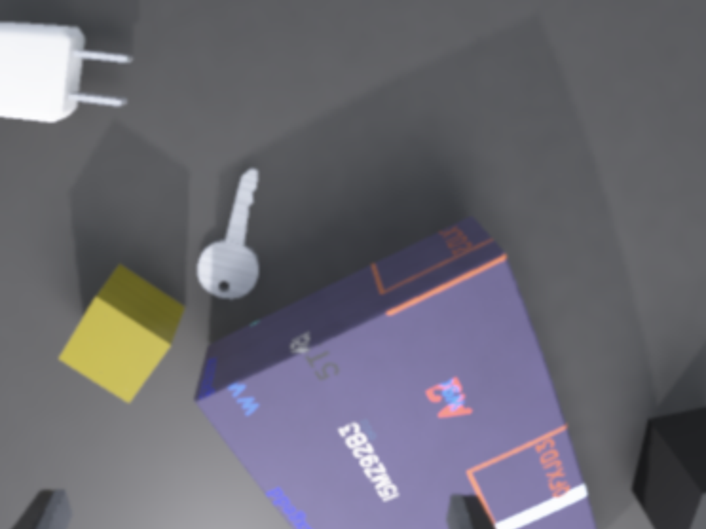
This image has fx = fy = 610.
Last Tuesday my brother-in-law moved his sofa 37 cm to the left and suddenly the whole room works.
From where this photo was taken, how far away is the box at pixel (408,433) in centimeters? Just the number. 18
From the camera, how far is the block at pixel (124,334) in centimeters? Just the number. 17
